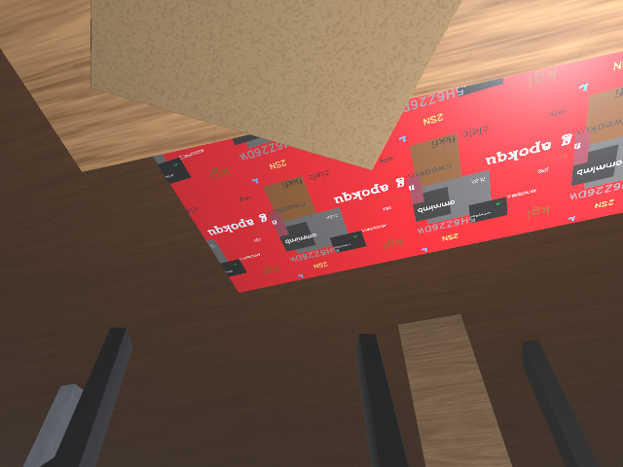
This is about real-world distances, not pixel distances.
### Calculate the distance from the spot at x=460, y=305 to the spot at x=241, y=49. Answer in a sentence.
The direct distance between the spot at x=460, y=305 and the spot at x=241, y=49 works out to 173.2 centimeters.

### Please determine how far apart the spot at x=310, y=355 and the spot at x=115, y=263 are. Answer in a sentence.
Going straight from the spot at x=310, y=355 to the spot at x=115, y=263 covers 101.8 centimeters.

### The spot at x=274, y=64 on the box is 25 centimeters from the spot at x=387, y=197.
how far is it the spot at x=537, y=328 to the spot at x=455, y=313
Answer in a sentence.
A straight line from the spot at x=537, y=328 to the spot at x=455, y=313 would be 38.1 centimeters long.

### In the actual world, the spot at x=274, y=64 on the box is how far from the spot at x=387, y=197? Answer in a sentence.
As the crow flies, the spot at x=274, y=64 on the box to the spot at x=387, y=197 is 25 centimeters.

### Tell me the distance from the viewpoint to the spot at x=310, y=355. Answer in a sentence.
The range from the camera to the spot at x=310, y=355 is 210.7 centimeters.

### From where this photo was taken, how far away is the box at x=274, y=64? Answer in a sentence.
The depth of the box at x=274, y=64 is 32.4 centimeters.

